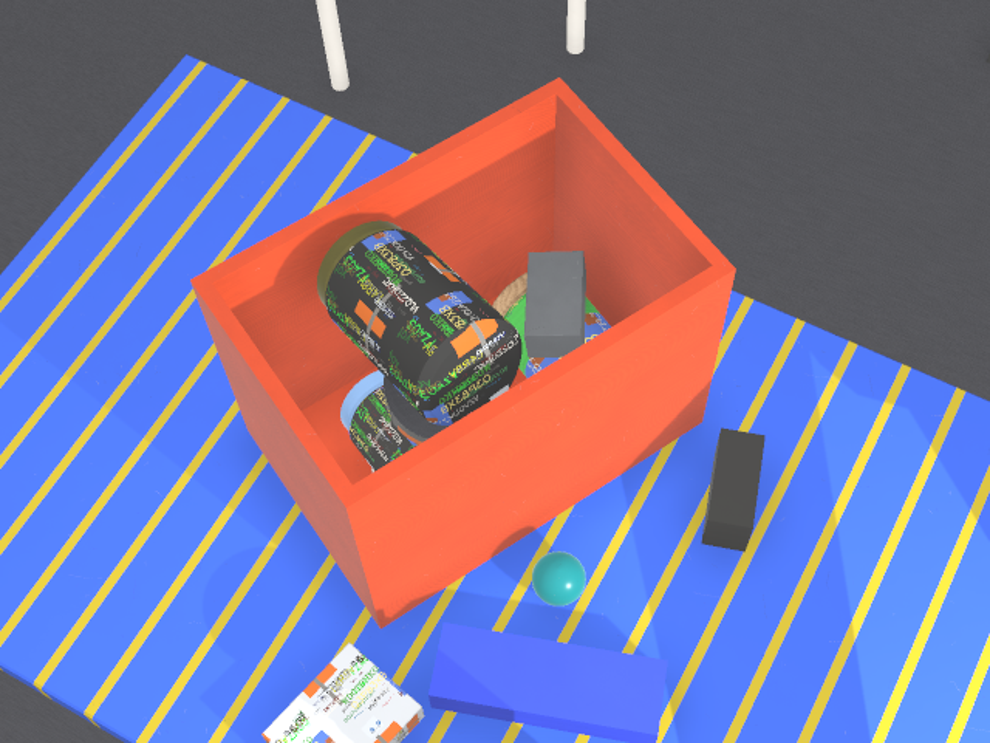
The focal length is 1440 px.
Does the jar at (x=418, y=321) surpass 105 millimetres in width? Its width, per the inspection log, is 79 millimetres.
no
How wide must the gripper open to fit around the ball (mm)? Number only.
38
